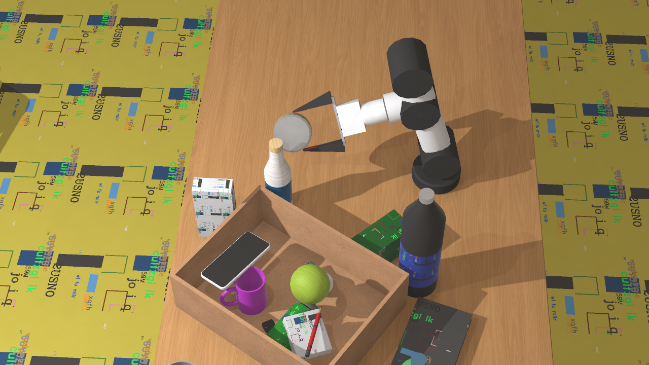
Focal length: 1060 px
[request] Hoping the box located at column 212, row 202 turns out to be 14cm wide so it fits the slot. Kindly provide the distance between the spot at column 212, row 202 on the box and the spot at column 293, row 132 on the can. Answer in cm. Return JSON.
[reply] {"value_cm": 24}
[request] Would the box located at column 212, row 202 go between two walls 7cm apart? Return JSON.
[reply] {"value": false}
